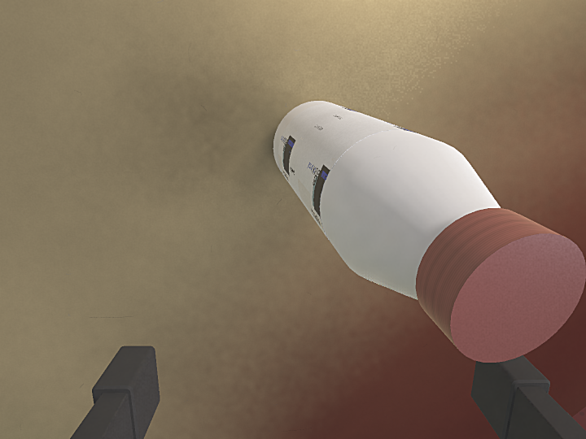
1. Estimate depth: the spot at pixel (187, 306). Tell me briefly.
22.5 cm.
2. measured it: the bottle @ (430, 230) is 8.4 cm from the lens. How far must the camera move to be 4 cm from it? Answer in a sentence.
It works out to 4.4 cm.
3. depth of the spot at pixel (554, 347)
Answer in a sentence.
It's 31.8 cm away.
